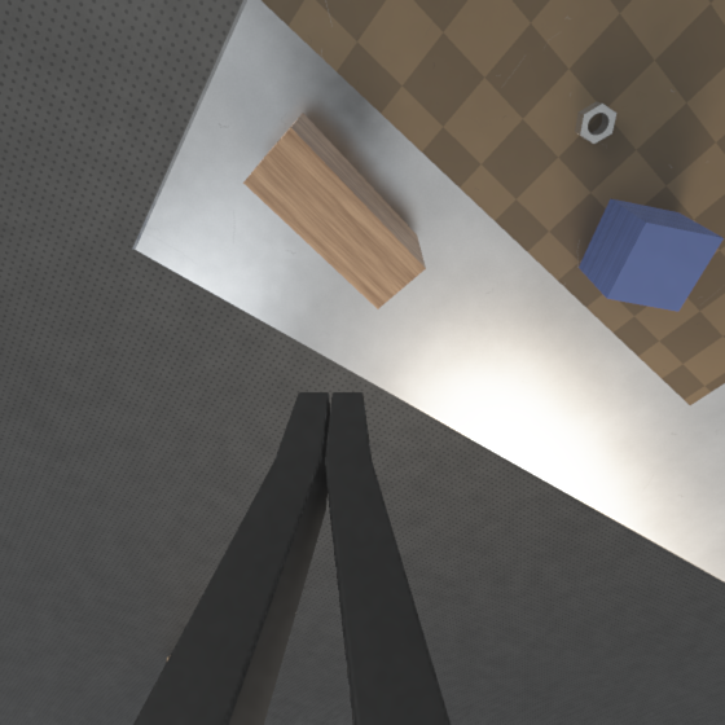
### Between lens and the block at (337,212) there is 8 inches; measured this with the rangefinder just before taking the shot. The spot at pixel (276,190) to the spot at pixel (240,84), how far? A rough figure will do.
2 inches

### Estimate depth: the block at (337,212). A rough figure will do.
8 inches

